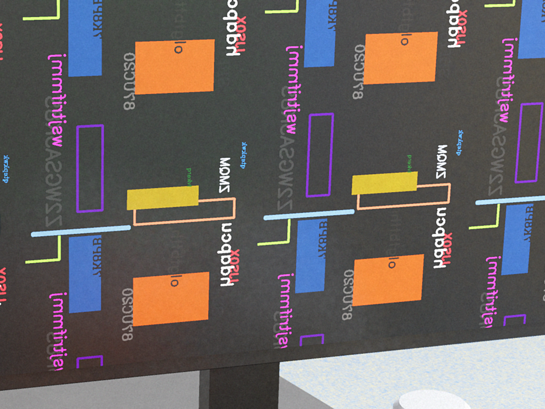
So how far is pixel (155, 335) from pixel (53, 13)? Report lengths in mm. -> 245
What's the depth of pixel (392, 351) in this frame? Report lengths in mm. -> 3881
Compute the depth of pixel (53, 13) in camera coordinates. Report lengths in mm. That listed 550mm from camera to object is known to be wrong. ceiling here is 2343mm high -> 1076
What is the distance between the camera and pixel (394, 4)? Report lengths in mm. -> 1157
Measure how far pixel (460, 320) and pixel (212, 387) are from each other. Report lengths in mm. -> 199
